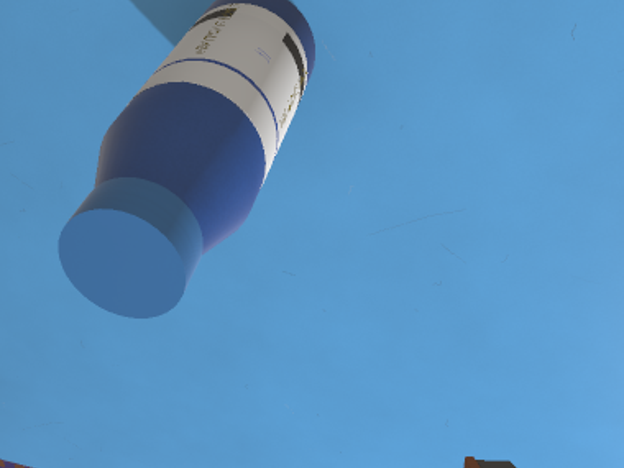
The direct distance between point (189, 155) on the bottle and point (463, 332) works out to 0.18 metres.
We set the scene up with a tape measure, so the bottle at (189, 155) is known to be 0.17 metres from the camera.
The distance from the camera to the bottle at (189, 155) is 0.17 metres.
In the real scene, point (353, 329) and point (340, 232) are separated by 0.05 metres, point to point.
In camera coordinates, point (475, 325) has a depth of 0.31 metres.
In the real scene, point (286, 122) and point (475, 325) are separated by 0.14 metres, point to point.
